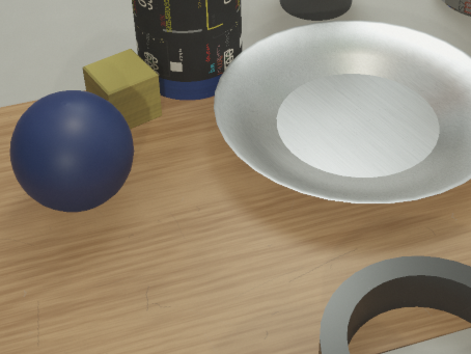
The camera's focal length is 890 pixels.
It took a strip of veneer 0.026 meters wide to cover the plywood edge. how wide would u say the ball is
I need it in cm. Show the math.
Distance from the camera: about 47.2 cm
Opposite edges: (10, 151), (133, 151)
Span in the image = 133 - 10 = 123 px
True span = distance from the camera * span in the image / focal length = 47.2 * 123 / 890 = 6.5 cm
